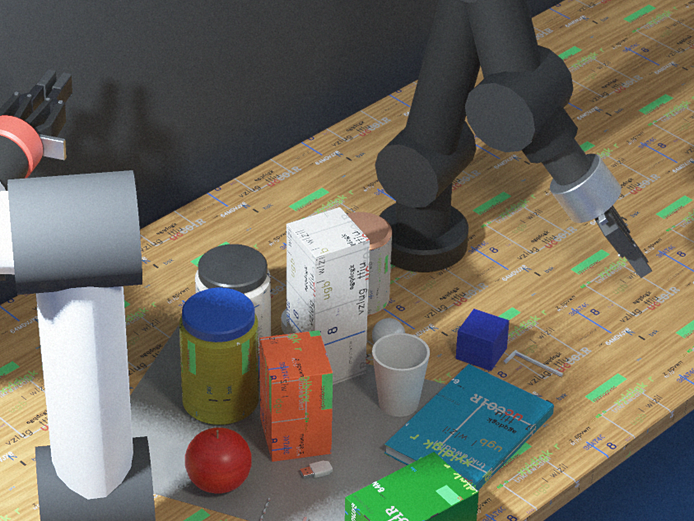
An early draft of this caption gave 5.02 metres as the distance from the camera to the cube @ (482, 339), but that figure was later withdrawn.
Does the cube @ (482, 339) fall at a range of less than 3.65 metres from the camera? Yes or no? yes
